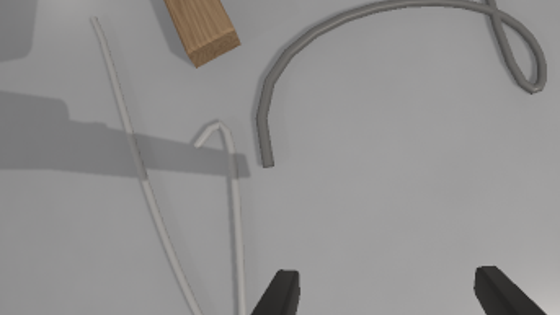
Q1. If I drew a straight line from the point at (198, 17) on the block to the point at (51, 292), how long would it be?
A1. 17.6 centimetres

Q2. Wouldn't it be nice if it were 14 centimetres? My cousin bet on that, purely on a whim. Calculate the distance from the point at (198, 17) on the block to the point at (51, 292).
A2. Straight line: 17.6 centimetres.

